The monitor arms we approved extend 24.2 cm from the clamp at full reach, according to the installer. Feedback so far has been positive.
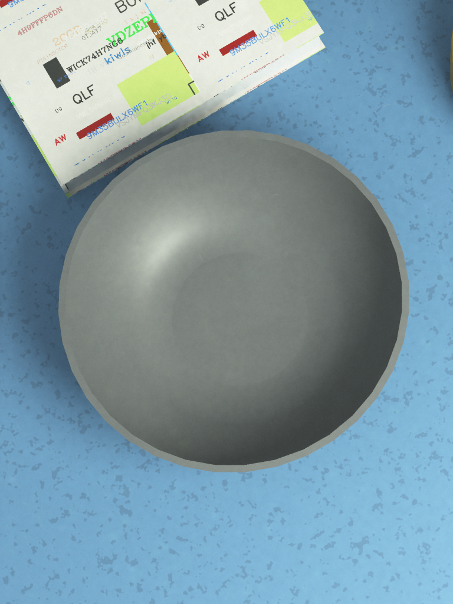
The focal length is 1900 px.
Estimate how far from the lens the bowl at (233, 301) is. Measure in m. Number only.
0.842
